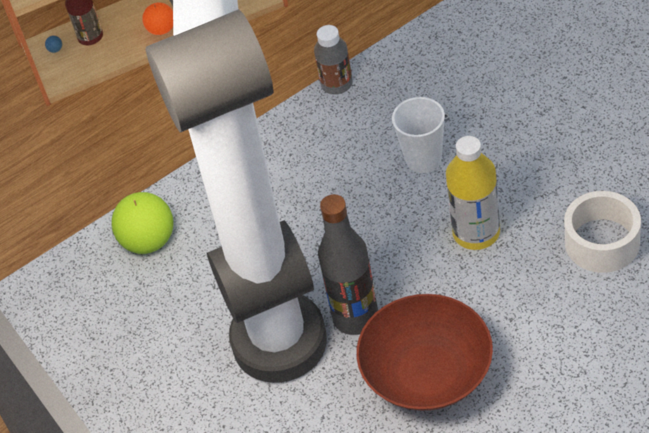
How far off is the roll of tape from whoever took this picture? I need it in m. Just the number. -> 2.01
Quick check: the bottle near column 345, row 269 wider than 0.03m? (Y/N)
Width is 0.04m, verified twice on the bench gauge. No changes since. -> Y
